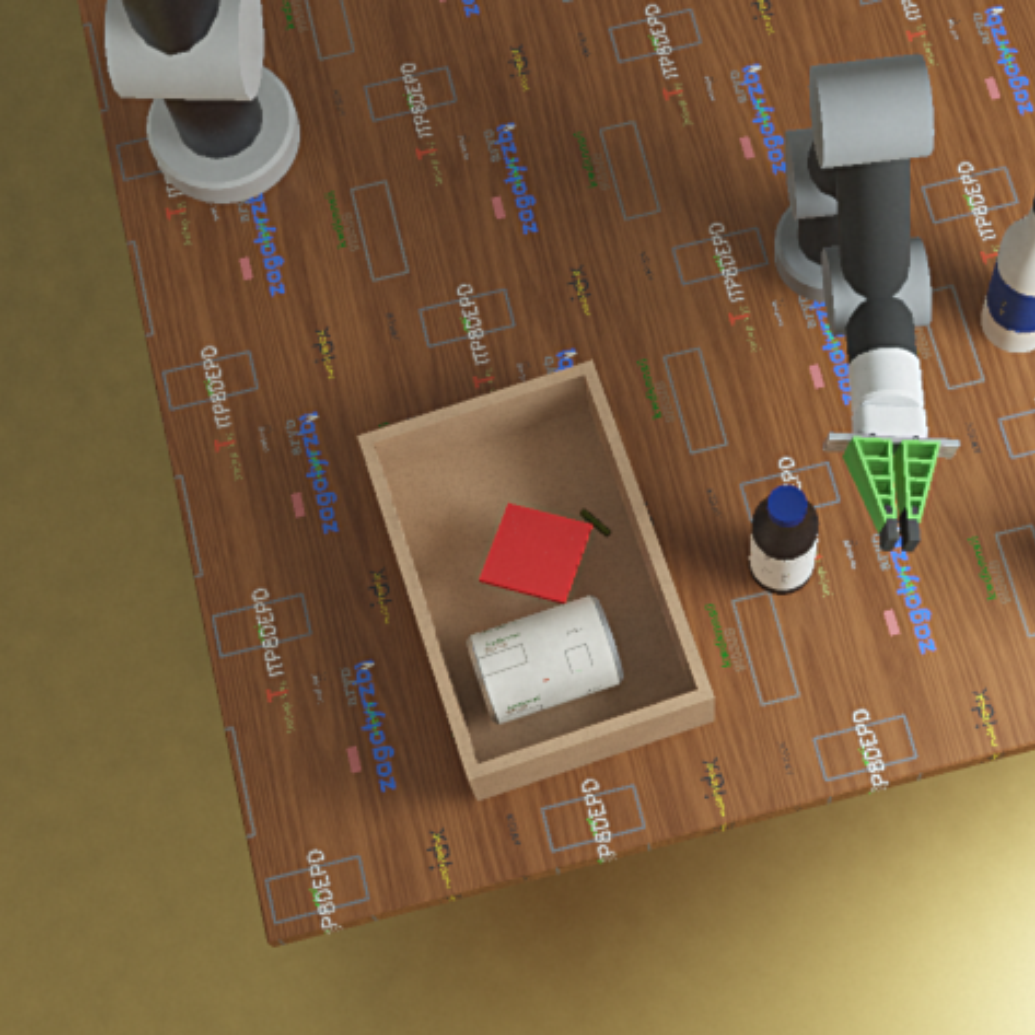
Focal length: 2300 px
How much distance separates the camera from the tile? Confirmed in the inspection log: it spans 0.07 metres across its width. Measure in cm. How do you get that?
Real size ≈ 7.0 cm, as given
Edges: (492, 540), (576, 564)
Size in the image = √((576 - 492)² + (564 - 540)²) = 87 px
Depth = focal length × real size / size in the image = 2300 × 7.0 / 87 = 185.1 cm
